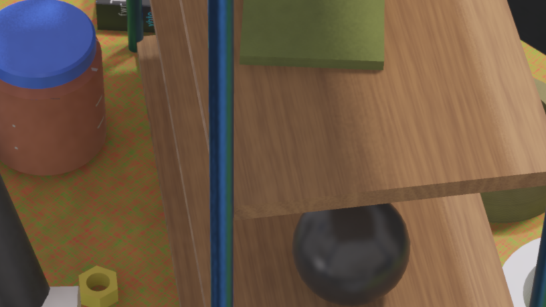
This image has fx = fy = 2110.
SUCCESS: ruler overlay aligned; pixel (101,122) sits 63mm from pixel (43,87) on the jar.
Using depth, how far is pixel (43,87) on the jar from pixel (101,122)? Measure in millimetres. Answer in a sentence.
The stated value is 63mm.

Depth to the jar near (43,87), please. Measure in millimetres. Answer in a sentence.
The depth is 1186mm.

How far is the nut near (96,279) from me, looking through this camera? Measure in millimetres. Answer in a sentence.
It's 1183mm away.

